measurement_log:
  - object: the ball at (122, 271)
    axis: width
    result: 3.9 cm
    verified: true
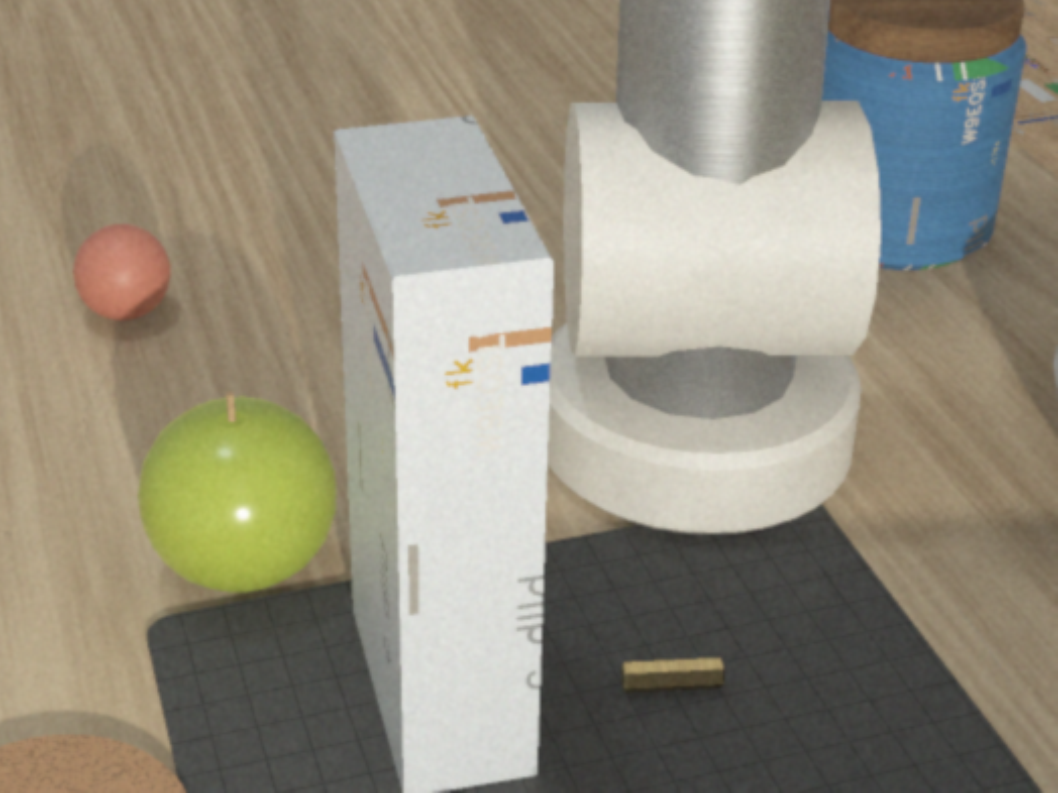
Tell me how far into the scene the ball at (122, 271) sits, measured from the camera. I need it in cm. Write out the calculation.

Physical span ≈ 3.9 cm, as given
Opposite edges: (88, 238), (155, 305)
Span in the image = √((155 - 88)² + (305 - 238)²) = 95 px
Focal length ≈ 1810 px
Depth = focal length · physical span / span in the image = 1810 · 3.9 / 95 = 74.3 cm
